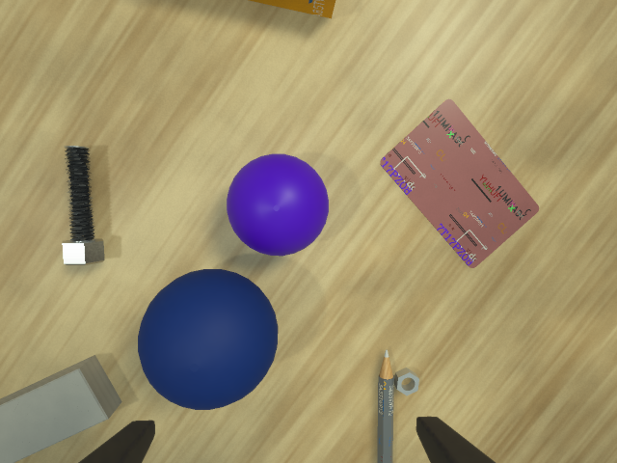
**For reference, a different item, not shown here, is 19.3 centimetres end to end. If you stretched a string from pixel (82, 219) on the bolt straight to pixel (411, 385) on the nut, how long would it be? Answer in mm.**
I get 209 mm.

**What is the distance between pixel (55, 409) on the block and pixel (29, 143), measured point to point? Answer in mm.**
It comes to 145 mm.

